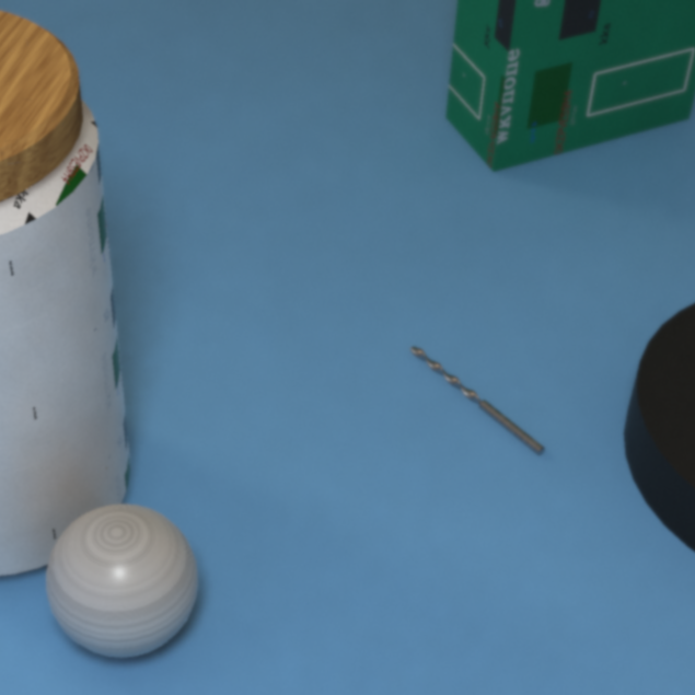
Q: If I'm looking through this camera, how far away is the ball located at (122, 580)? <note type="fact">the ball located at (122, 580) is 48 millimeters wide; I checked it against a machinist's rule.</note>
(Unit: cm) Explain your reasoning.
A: Real span ≈ 4.8 cm (from the question)
Edges: (67, 634), (175, 526)
Span in the image = √((175 − 67)² + (634 − 526)²) = 153 px
Focal length ≈ 1470 px
Depth = focal length × real span ÷ span in the image = 1470 × 4.8 ÷ 153 = 46.1 cm
